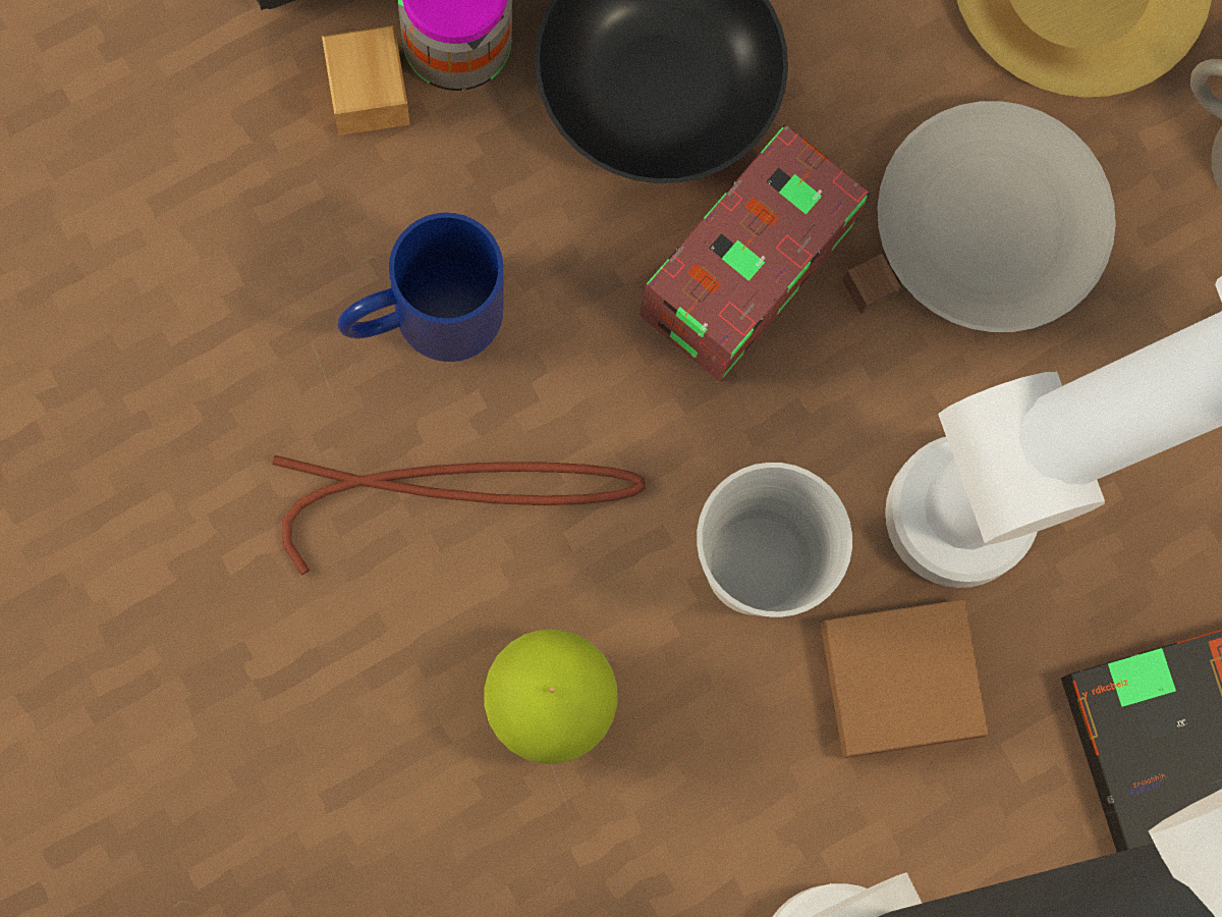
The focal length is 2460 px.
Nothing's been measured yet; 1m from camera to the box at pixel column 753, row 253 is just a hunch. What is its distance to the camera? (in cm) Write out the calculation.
Actual span ≈ 14.6 cm
Edge pixels: (674, 343), (830, 161)
Span in pixels = sqrt((830 - 674)^2 + (343 - 161)^2) = 240 px
Depth = focal length * actual span / span in pixels = 2460 * 14.6 / 240 = 149.7 cm
